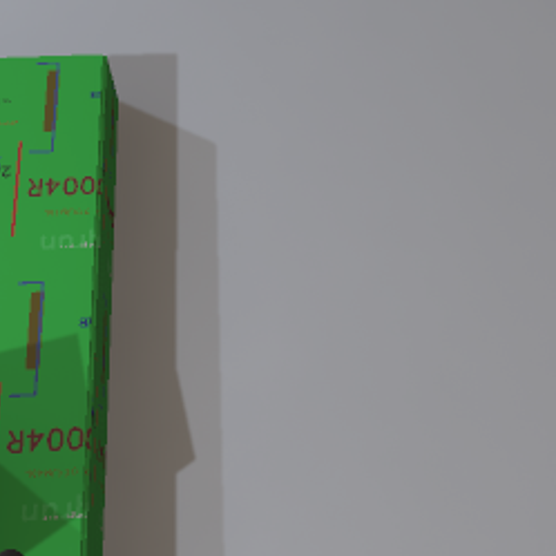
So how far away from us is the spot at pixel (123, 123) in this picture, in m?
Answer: About 0.286 metres
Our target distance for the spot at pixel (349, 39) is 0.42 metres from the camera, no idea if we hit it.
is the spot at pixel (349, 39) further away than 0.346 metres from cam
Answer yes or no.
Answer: No
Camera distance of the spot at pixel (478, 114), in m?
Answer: About 0.288 metres
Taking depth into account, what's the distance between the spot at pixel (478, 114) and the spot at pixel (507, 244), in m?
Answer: About 0.042 metres
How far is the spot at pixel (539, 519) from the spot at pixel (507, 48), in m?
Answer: About 0.138 metres
